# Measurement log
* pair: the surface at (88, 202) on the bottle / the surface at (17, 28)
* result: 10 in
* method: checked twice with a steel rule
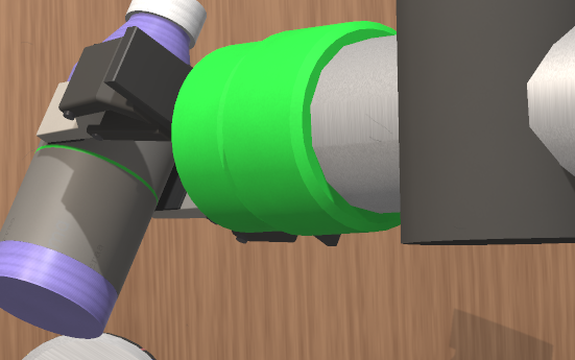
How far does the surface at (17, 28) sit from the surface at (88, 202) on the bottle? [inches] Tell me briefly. 10 in, going by the figure you gave.
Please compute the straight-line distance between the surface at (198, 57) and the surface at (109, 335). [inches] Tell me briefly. Straight line: 4.7 in.
